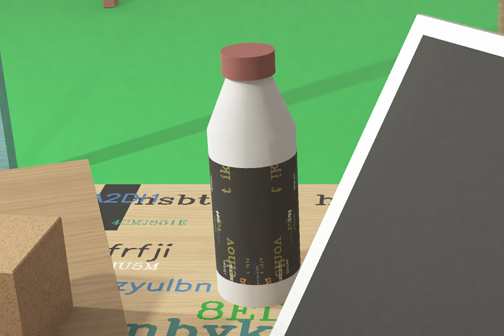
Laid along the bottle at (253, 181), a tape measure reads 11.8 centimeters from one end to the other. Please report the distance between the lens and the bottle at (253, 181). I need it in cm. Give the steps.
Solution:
Actual size = 11.8 cm (your figure)
Opposite edges: (247, 42), (259, 307)
Size in pixels = √((259 - 247)² + (307 - 42)²) = 265 px
Focal length ≈ 980 px
Distance = focal length · actual size / size in pixels = 980 · 11.8 / 265 = 43.6 cm
